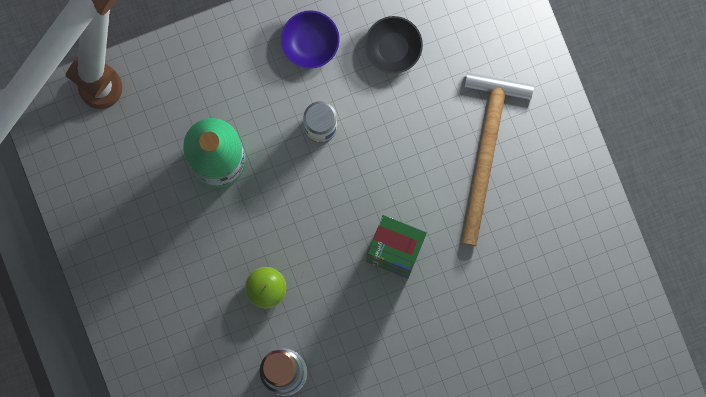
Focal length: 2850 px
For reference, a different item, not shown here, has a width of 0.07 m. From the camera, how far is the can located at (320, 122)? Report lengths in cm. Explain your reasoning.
True size ≈ 5.1 cm
Edges: (304, 122), (336, 122)
Size in the image = 336 - 304 = 32 px
Distance from the camera = focal length * true size / size in the image = 2850 * 5.1 / 32 = 454.2 cm
